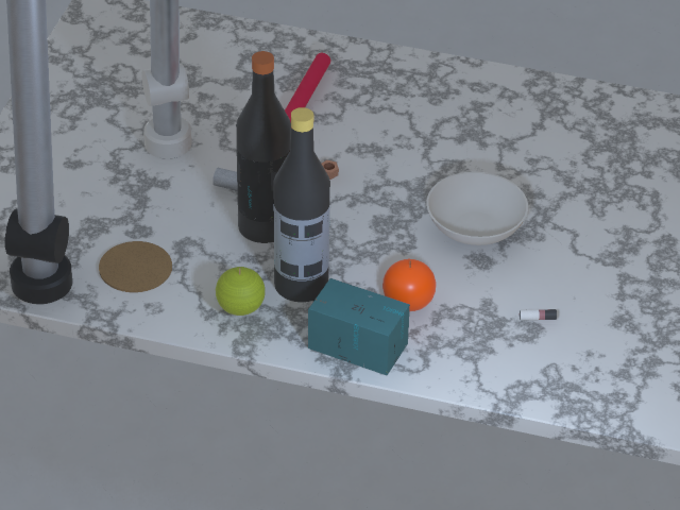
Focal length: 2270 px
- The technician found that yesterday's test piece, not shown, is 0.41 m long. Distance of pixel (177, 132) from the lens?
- approx. 3.35 m
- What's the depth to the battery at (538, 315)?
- approx. 3.11 m
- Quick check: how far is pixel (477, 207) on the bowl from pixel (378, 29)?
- approx. 1.96 m
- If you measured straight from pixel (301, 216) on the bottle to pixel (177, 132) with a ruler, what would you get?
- approx. 0.4 m
